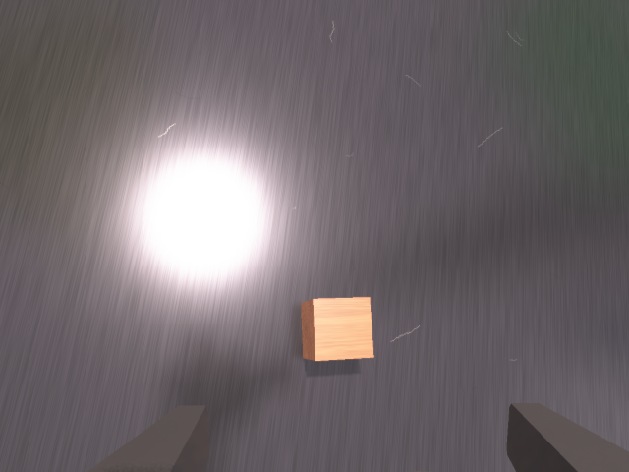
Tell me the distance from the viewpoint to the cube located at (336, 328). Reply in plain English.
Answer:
In camera coordinates, the cube located at (336, 328) has a depth of 24.7 centimeters.
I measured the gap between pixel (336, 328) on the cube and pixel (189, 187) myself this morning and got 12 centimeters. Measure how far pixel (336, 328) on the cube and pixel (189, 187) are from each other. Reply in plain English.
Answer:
The distance from pixel (336, 328) on the cube to pixel (189, 187) is 12 centimeters.
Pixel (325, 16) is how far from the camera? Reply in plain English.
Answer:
The depth of pixel (325, 16) is 32.2 centimeters.
